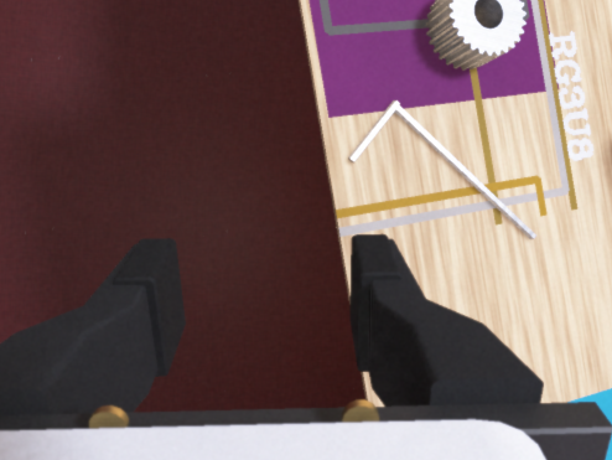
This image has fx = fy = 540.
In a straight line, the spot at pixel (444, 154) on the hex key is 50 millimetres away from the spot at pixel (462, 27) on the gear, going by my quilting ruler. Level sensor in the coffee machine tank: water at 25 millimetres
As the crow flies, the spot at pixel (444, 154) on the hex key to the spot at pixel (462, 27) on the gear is 50 millimetres.
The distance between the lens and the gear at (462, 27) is 206 millimetres.
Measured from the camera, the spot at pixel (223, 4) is 929 millimetres away.
